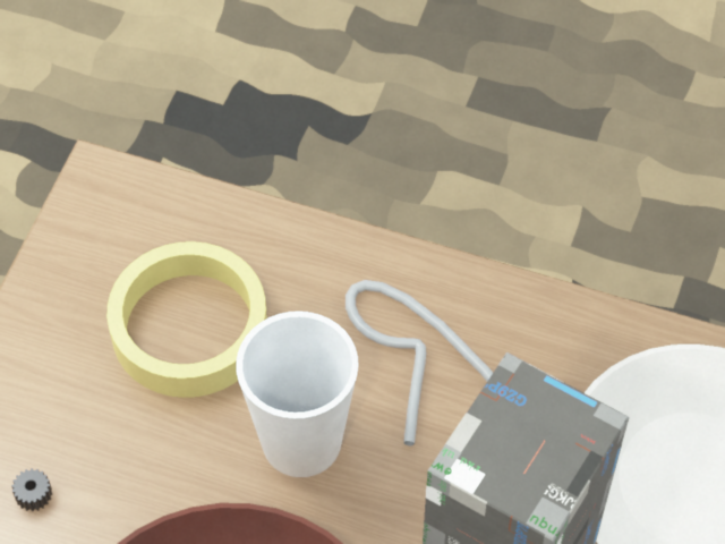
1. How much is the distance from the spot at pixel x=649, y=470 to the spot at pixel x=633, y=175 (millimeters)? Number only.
1139
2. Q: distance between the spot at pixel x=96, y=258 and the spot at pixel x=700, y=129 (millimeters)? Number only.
1212
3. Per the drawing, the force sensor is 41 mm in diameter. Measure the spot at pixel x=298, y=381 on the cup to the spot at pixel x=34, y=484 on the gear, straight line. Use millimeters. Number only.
161
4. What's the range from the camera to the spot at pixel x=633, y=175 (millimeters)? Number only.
2171
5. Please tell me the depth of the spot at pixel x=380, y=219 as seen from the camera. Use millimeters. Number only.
2138
